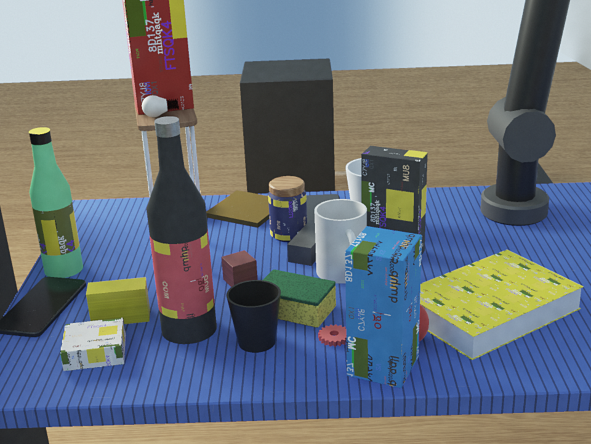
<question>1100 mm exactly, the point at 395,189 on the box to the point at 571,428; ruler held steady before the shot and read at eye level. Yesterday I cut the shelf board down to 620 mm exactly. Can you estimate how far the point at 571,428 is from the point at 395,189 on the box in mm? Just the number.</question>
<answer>1100</answer>
